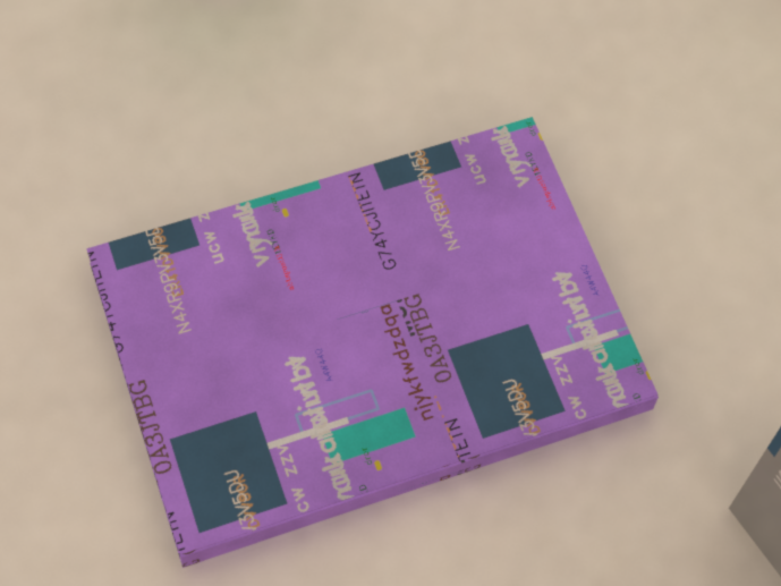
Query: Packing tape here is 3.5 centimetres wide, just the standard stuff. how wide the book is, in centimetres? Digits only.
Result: 15.8
